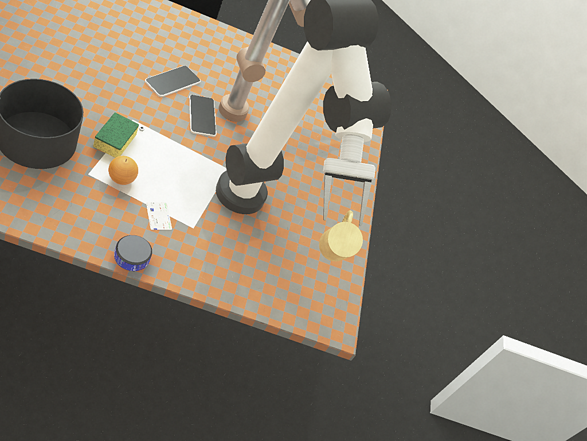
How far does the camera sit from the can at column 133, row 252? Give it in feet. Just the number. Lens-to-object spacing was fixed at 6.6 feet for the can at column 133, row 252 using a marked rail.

6.6

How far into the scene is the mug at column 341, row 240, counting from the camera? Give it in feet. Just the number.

5.9

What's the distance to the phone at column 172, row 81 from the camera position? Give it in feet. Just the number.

8.3

